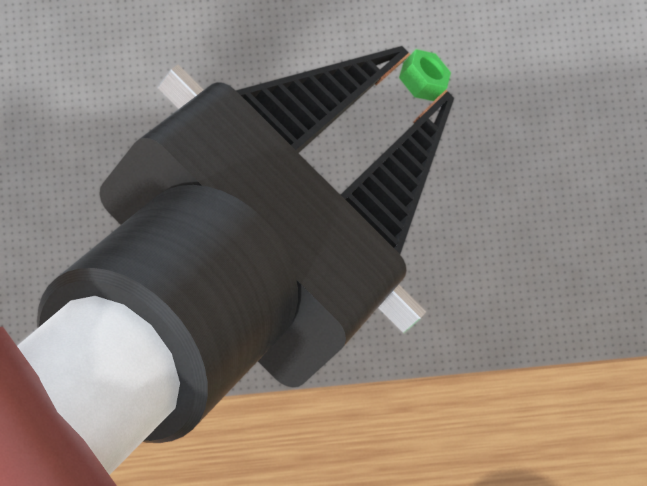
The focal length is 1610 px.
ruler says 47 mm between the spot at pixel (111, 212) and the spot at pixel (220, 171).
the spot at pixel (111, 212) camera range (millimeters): 586
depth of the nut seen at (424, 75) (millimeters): 695
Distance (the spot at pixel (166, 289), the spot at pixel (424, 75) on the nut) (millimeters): 227
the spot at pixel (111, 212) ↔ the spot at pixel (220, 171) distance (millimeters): 47
